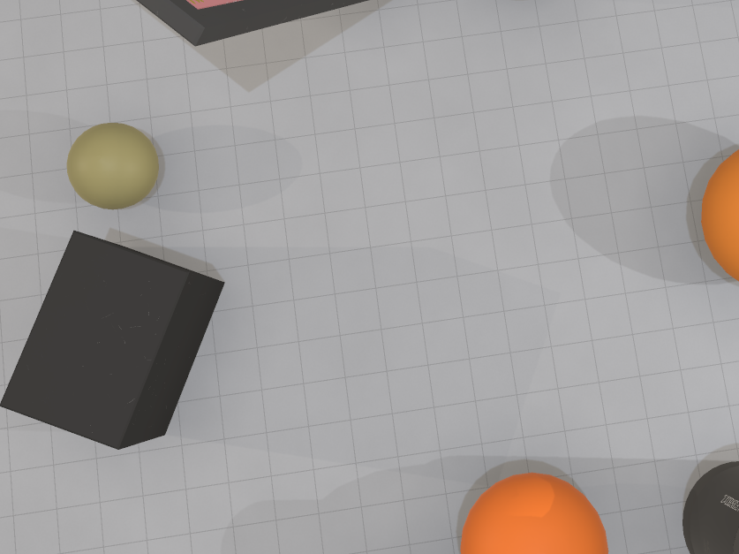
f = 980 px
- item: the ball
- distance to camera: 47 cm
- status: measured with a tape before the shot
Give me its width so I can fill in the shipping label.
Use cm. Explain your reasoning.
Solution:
Distance = 47.0 cm (as stated)
Edge pixels: (67, 166), (158, 166)
Apparent size = 158 - 67 = 91 px
Physical size = distance · apparent size / focal length = 47.0 · 91 / 980 = 4.4 cm
